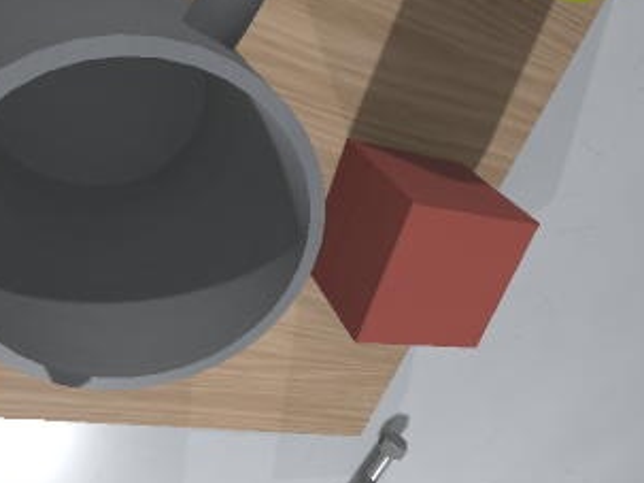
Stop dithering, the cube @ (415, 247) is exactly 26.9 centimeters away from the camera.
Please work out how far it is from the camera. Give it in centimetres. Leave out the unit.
26.9

